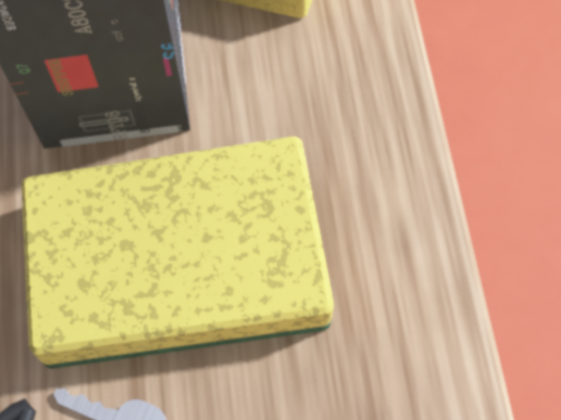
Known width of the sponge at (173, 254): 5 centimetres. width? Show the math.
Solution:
True size = 5.0 cm (your figure)
There's nothing to calculate: the width is 5.0 cm.
